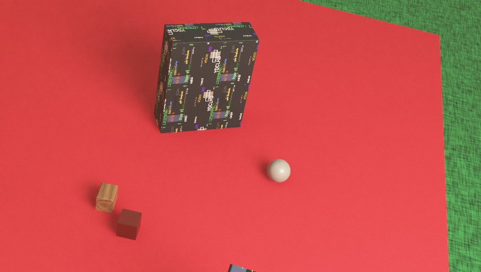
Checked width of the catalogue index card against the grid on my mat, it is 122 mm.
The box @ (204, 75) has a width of 170 mm.
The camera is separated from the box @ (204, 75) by 1319 mm.
